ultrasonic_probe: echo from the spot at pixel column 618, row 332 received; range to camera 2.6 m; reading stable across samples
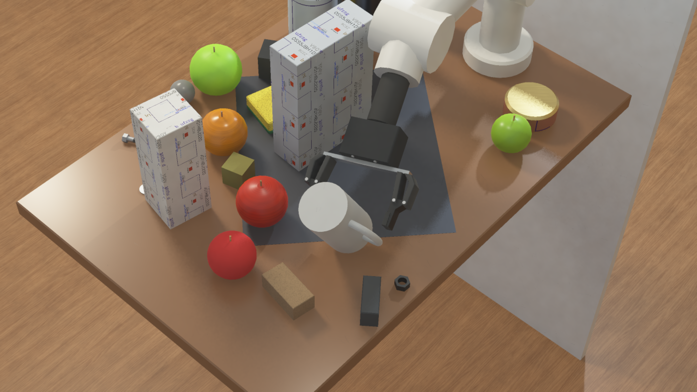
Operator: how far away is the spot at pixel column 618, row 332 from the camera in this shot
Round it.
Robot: The spot at pixel column 618, row 332 has a depth from the camera of 2.6 m.
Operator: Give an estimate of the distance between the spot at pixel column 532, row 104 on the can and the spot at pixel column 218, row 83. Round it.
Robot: Between the spot at pixel column 532, row 104 on the can and the spot at pixel column 218, row 83, the distance is 0.5 m.
